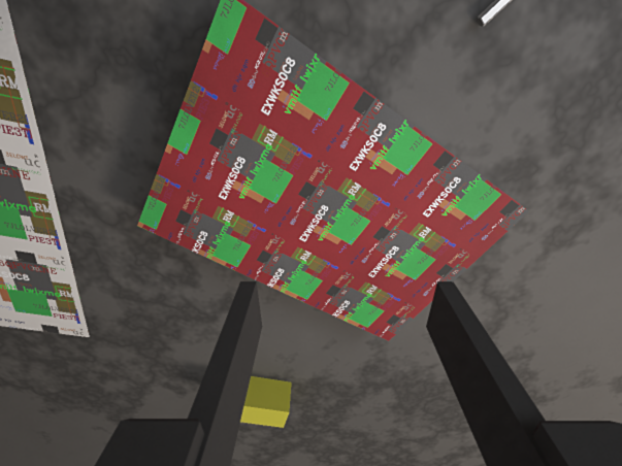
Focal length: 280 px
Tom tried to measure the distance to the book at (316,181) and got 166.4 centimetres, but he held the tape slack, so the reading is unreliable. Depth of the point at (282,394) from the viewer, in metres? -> 0.301
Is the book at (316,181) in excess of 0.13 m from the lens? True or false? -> True.
